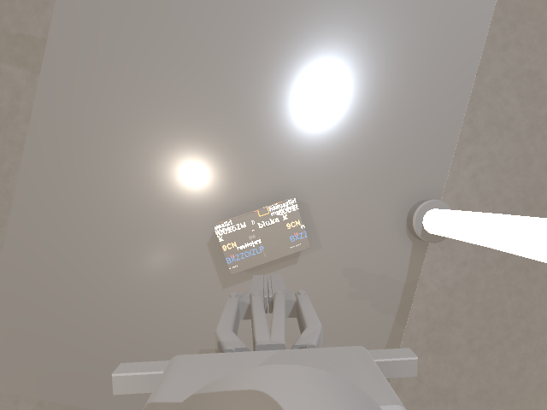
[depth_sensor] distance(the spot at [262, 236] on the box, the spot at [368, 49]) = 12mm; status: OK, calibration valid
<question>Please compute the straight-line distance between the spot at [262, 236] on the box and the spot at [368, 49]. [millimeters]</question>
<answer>I think there's been a mix-up: it looks like 434mm, not 12mm.</answer>
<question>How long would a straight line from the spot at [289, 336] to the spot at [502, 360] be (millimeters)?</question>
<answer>About 1863mm.</answer>
